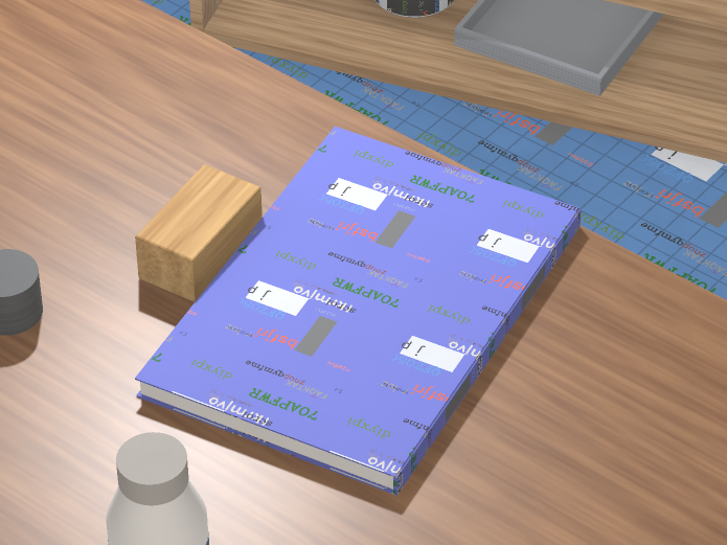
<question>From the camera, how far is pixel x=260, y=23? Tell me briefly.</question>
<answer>Somewhere near 2.97 m.</answer>
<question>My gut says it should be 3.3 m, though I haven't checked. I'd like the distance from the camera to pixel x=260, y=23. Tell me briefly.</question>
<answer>Roughly 2.97 m.</answer>
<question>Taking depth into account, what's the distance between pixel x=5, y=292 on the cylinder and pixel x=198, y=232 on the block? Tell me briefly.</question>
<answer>Straight line: 0.1 m.</answer>
